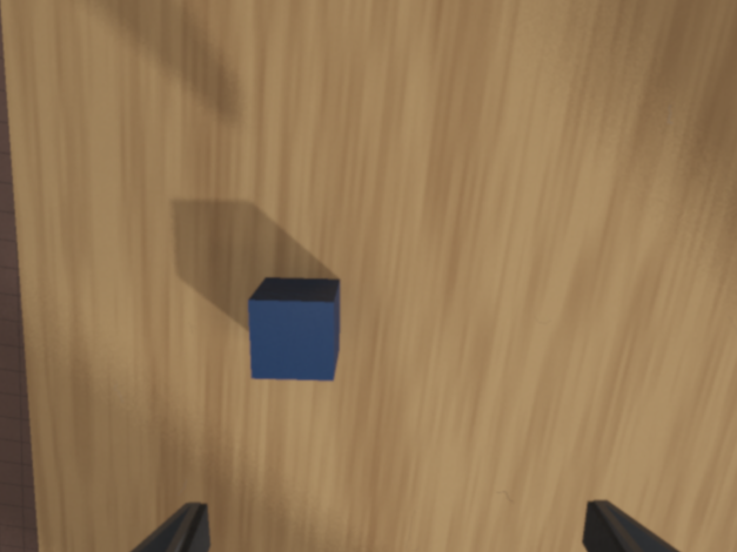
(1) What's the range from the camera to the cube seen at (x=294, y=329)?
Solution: ~18.6 cm
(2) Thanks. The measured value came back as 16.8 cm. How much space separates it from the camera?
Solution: 16.8 cm
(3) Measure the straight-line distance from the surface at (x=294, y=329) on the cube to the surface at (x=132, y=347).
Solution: ~7.1 cm
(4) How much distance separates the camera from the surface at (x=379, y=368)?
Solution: ~19.9 cm
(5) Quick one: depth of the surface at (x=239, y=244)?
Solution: ~18.8 cm
